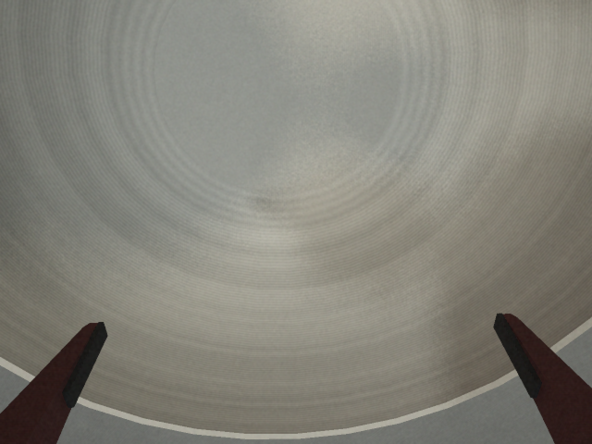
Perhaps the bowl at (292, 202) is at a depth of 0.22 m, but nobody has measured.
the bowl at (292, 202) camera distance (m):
0.17
